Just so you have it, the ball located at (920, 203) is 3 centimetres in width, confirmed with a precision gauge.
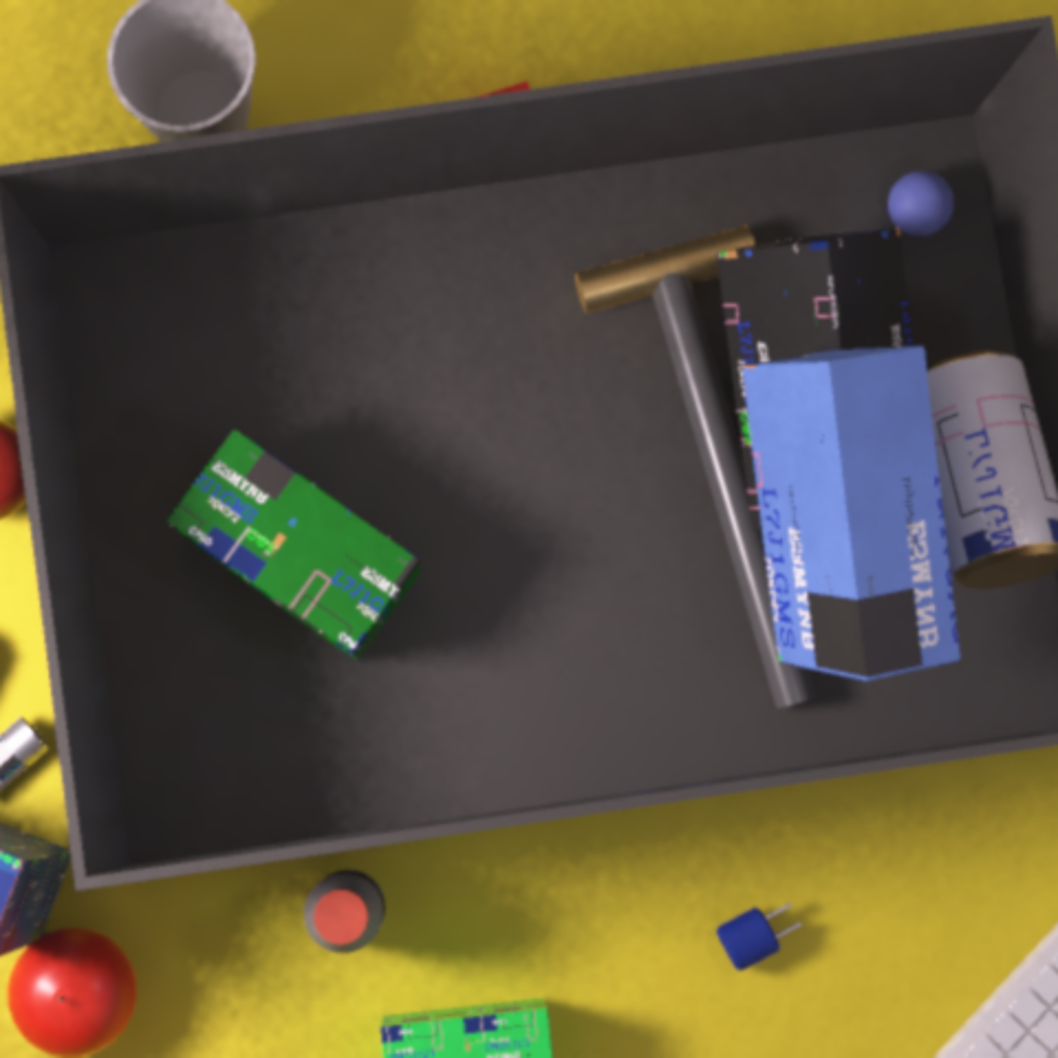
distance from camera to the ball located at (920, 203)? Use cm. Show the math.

Physical size = 3.0 cm (your figure)
Endpoints: (889, 203), (953, 203)
Apparent size = 953 - 889 = 64 px
Focal length ≈ 2250 px
Depth = focal length · physical size / apparent size = 2250 · 3.0 / 64 = 105.5 cm
